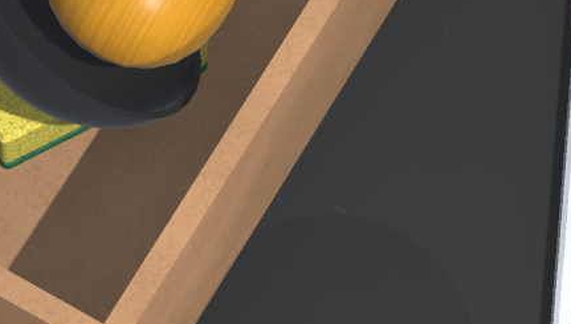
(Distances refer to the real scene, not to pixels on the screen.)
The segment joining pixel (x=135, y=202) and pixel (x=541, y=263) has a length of 168 mm.
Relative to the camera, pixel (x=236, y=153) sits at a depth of 1101 mm.
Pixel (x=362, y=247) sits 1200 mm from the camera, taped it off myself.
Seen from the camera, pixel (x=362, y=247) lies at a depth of 1200 mm.
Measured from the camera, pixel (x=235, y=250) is 1182 mm away.
